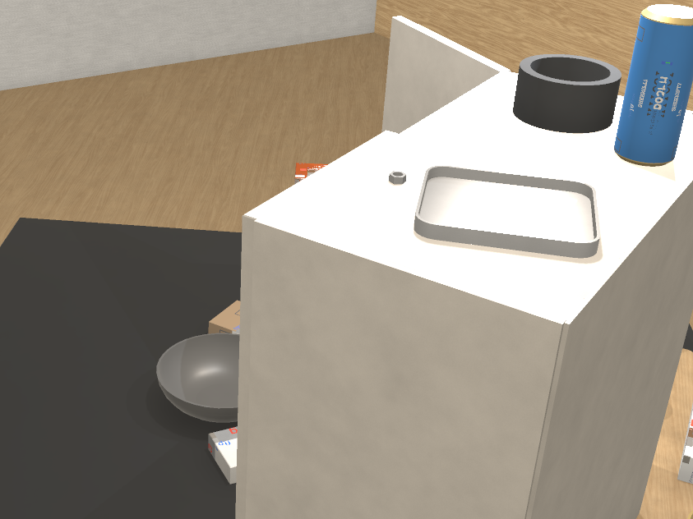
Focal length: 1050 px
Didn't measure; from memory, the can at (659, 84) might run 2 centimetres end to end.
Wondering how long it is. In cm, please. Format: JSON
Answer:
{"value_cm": 14}
